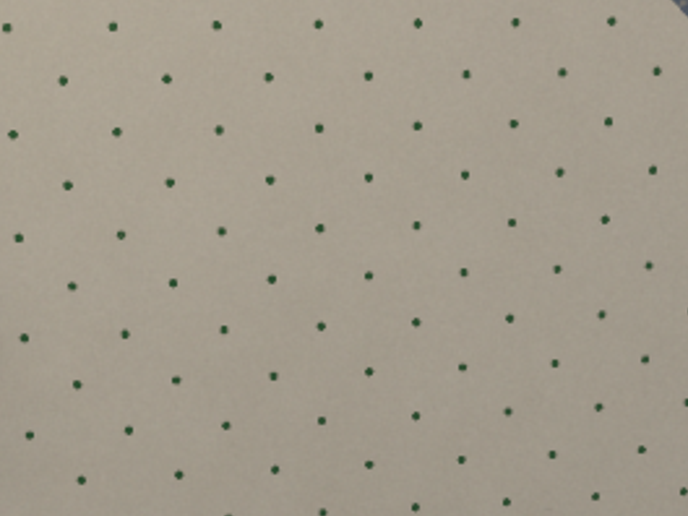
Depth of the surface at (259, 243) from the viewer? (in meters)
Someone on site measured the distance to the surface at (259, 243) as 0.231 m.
0.231 m

